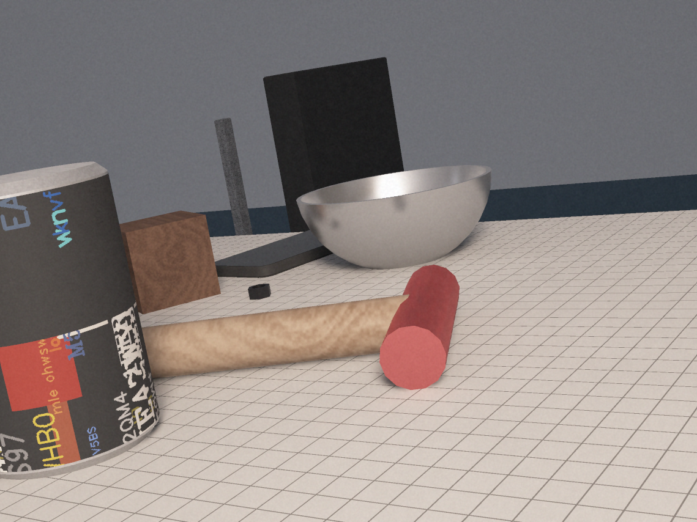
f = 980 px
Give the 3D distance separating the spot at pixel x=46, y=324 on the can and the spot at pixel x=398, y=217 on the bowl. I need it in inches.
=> Roughly 10.9 in.
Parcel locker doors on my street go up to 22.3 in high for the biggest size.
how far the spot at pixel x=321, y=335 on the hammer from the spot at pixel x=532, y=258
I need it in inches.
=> Roughly 7.8 in.
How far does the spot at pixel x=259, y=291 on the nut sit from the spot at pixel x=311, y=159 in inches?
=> Roughly 91 in.
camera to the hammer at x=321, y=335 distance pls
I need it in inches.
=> Roughly 17.4 in.
